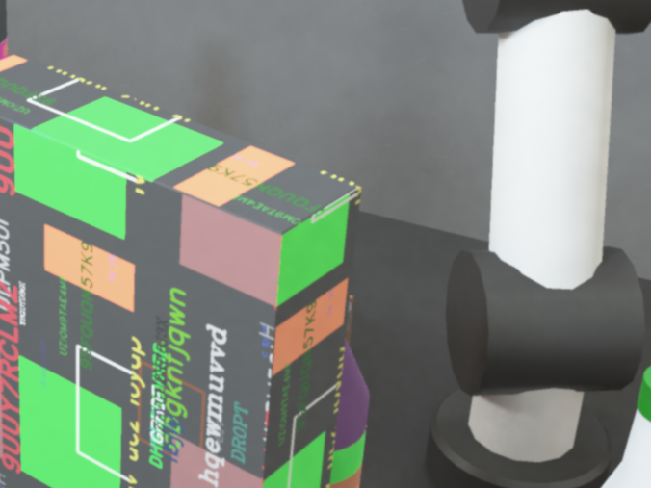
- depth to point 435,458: 0.97 m
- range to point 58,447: 0.73 m
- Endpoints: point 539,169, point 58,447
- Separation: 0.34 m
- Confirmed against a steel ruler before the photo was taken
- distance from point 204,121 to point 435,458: 0.84 m
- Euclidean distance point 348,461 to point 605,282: 0.21 m
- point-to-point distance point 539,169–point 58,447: 0.34 m
